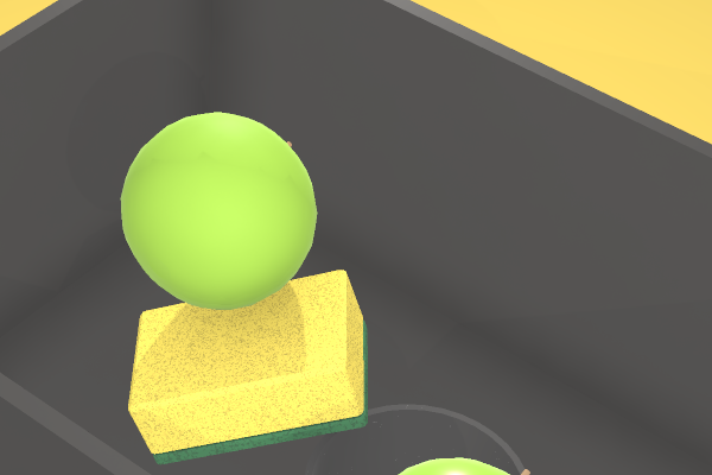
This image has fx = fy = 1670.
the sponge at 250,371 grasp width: 0.059 meters.
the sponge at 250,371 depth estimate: 0.675 meters.
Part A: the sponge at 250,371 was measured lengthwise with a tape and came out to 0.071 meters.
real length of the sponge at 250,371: 0.071 meters.
